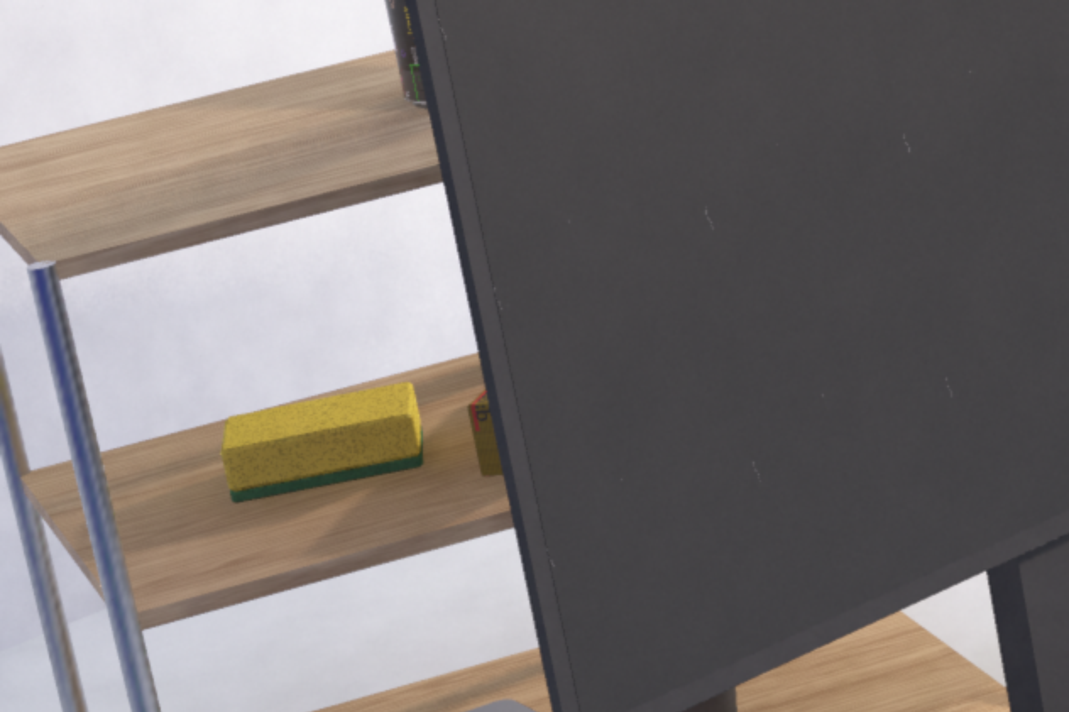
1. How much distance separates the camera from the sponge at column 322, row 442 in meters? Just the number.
2.25
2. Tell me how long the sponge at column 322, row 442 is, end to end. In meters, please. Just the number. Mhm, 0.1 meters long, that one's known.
0.1
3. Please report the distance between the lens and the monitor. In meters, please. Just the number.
2.05
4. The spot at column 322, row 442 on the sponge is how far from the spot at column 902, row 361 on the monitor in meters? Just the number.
0.35
